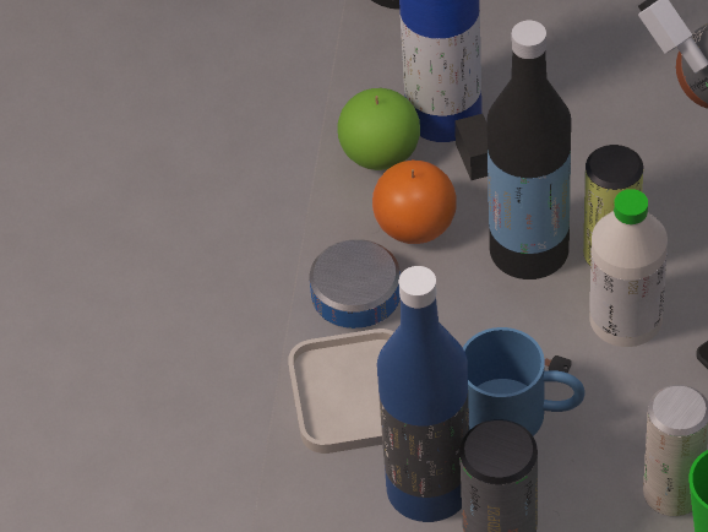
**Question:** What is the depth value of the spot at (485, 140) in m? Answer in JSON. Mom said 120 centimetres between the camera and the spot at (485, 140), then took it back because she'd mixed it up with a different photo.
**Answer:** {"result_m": 2.61}

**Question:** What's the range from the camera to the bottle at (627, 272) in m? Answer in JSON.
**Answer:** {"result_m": 2.4}

